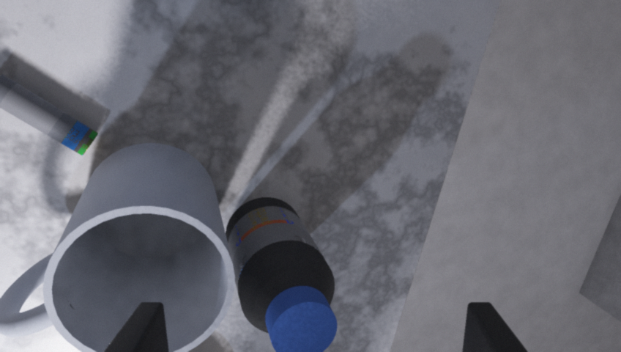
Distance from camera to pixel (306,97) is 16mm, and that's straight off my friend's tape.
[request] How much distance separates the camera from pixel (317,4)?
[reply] 261mm
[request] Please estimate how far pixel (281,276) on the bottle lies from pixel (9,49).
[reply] 171mm
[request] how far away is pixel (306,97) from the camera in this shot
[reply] That 16mm doesn't fit this picture. I'd estimate 277mm.
